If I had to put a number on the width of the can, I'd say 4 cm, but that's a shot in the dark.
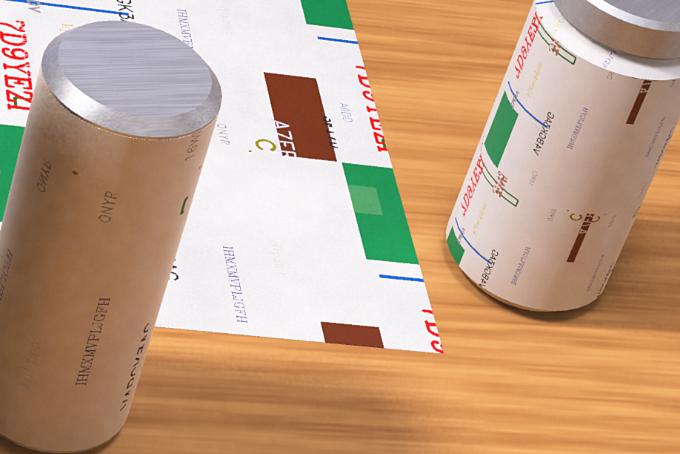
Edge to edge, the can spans 5.2 cm.
